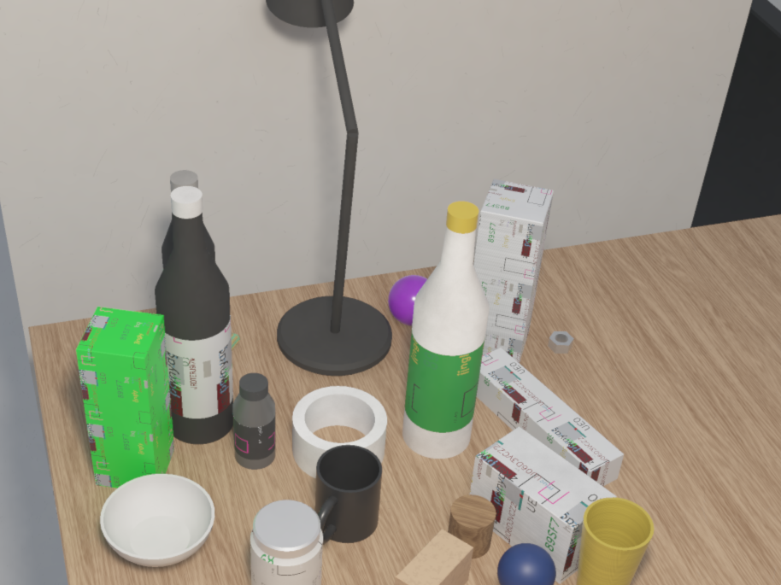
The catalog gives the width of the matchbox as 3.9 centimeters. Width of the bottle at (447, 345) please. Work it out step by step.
Depth ≈ 125.5 cm
Edges: (411, 325), (485, 333)
Span in pixels = √((485 - 411)² + (333 - 325)²) = 74 px
Focal length ≈ 1240 px
Actual span = depth × span in pixels / focal length = 125.5 × 74 / 1240 = 7.5 cm
